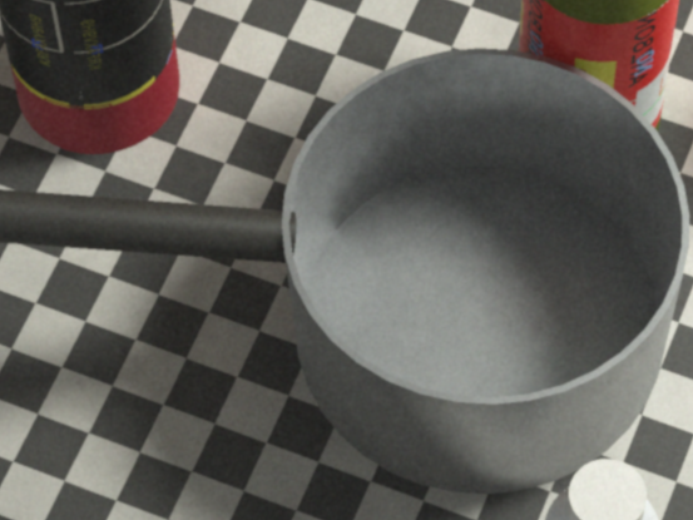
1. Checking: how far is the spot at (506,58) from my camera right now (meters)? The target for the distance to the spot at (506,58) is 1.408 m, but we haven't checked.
1.206 m
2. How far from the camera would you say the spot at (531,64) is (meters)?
1.206 m
